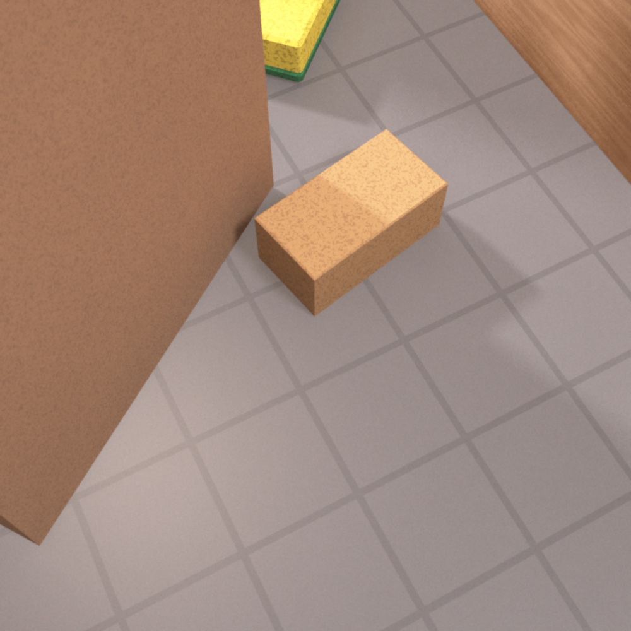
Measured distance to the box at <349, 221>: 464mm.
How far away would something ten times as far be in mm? 4640mm.
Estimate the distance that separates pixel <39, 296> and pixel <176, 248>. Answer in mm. 112mm.
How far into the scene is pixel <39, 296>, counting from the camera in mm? 326mm.
